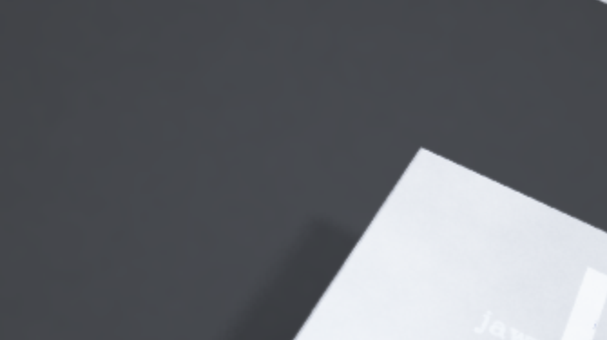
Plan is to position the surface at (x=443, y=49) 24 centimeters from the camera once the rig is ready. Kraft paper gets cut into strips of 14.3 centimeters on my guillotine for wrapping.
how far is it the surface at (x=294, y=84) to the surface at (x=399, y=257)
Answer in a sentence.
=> Going straight from the surface at (x=294, y=84) to the surface at (x=399, y=257) covers 16.6 centimeters.
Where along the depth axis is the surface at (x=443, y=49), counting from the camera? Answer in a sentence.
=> The surface at (x=443, y=49) has a depth from the camera of 37.2 centimeters.
